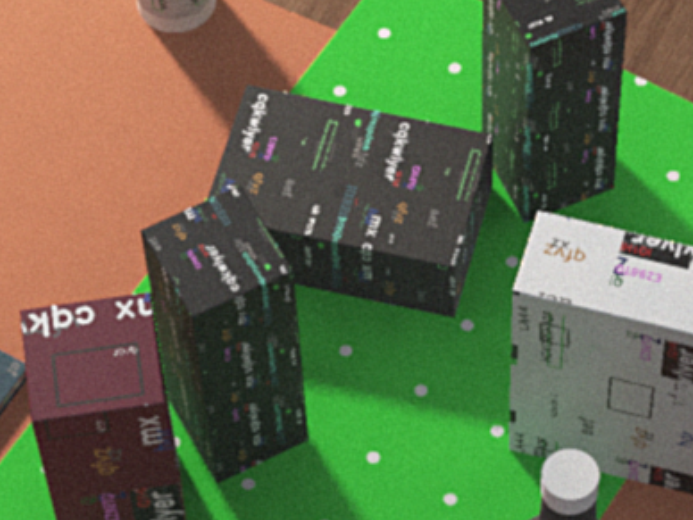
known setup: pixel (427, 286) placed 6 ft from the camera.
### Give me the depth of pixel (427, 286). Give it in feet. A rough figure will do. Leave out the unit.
6

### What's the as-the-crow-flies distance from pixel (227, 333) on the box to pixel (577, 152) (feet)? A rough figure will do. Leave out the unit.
1

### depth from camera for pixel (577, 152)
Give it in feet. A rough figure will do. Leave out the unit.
6

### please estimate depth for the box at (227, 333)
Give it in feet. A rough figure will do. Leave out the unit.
5

